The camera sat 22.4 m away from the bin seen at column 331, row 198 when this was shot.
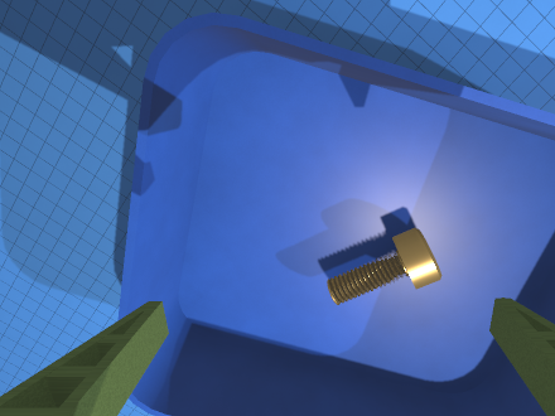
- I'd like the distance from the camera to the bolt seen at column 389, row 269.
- Approximately 20.7 centimeters.
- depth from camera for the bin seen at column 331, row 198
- 22.4 m can't be right. It looks like about 22.4 centimeters.
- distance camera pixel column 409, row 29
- I'd estimate 18.5 centimeters.
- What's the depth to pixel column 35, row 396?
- It's 8.3 centimeters away.
